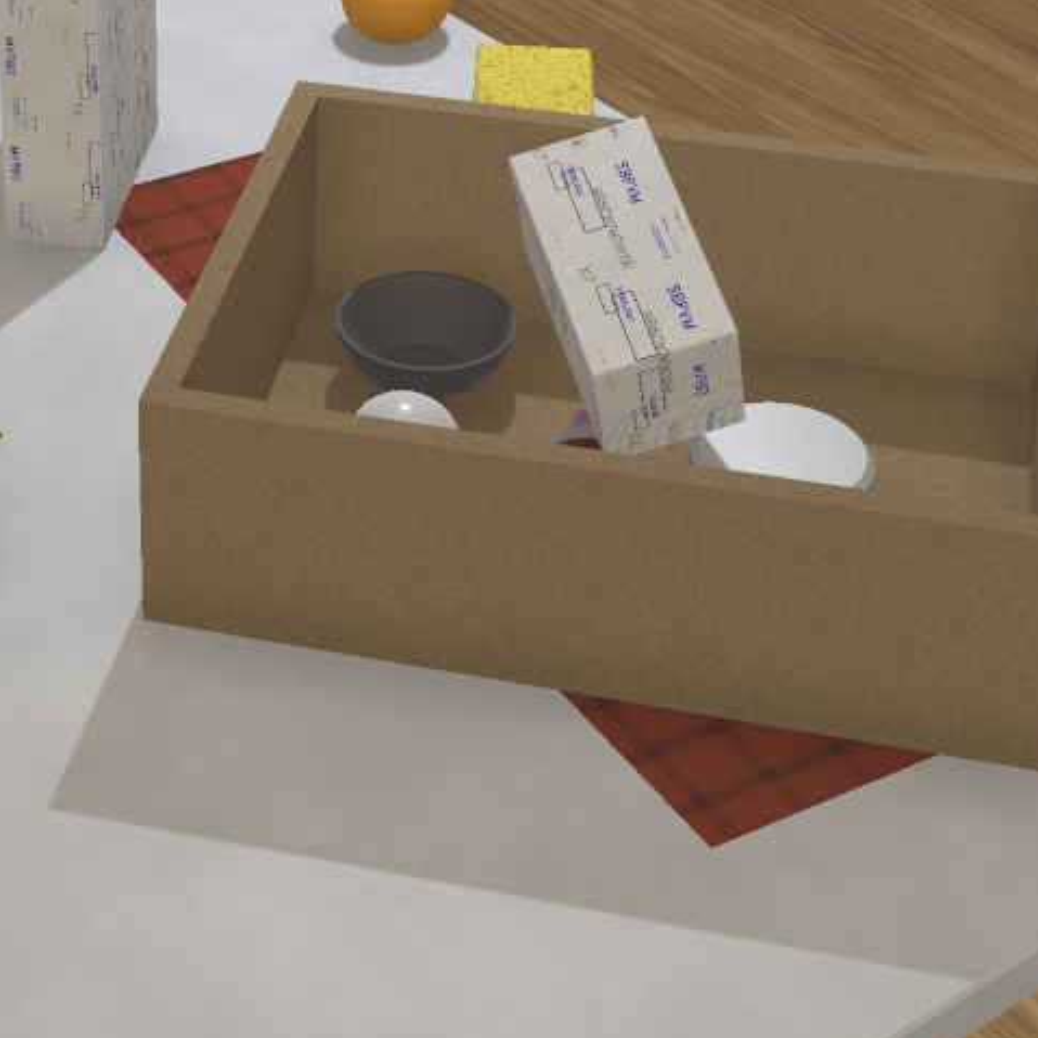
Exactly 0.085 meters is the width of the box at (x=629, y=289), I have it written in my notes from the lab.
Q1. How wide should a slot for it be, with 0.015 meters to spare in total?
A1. 0.1 meters

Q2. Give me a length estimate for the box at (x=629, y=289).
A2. Approx. 0.171 meters

